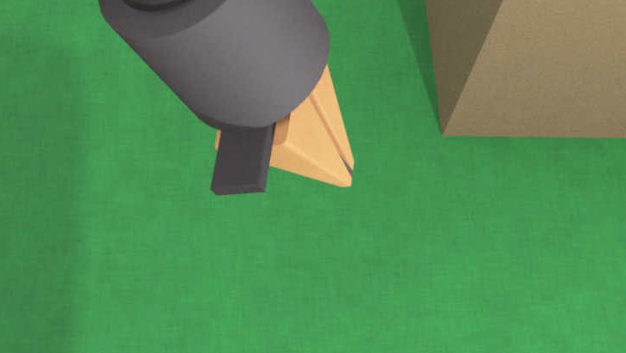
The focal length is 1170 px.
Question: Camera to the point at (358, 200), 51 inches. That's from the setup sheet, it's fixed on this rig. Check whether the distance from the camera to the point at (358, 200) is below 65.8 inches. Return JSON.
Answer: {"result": true}

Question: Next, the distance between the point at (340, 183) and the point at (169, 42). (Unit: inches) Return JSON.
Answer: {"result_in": 4.1}

